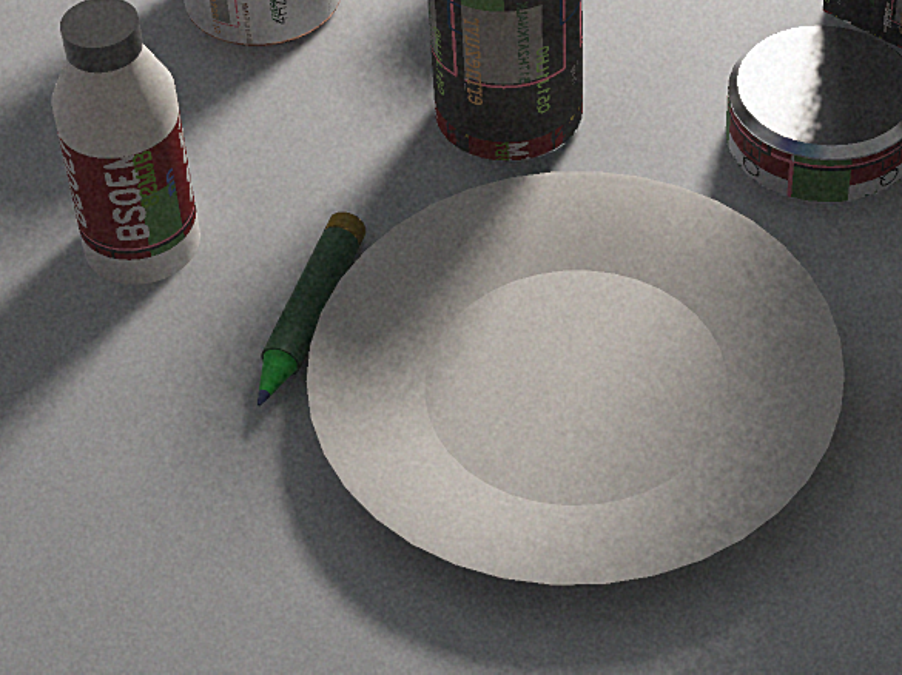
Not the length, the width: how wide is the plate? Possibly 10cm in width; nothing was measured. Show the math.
Depth ≈ 89.0 cm
Opposite edges: (307, 377), (844, 377)
Size in pixels = 844 - 307 = 537 px
Focal length ≈ 2280 px
Physical size = depth · size in pixels / focal length = 89.0 · 537 / 2280 = 21.0 cm
